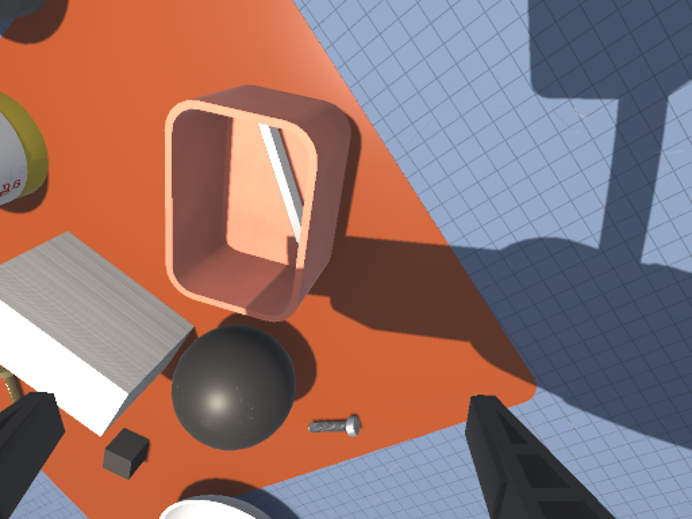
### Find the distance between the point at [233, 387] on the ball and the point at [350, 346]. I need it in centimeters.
7.3 centimetres

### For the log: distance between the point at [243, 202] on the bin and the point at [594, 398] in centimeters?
20.9 centimetres

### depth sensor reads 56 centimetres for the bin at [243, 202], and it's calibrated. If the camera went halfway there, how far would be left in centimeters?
28 centimetres

